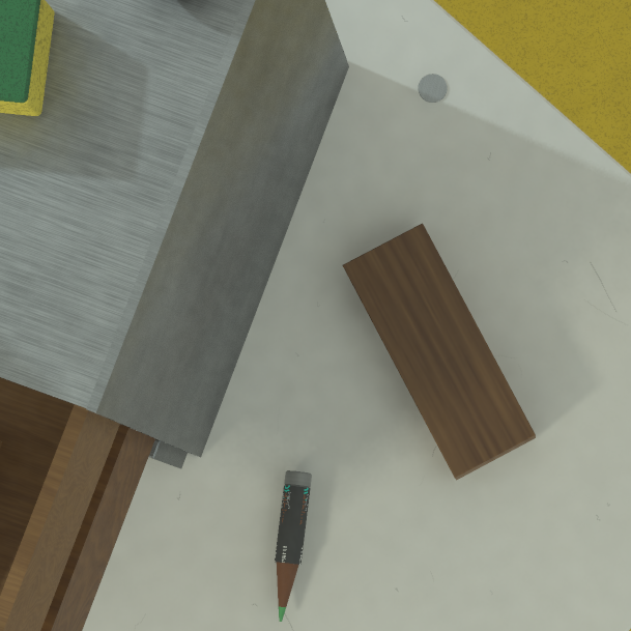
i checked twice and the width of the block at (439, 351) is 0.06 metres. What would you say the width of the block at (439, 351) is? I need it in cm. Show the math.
Physical size = 6.0 cm (your figure)
There's nothing to calculate: the width is 6.0 cm.
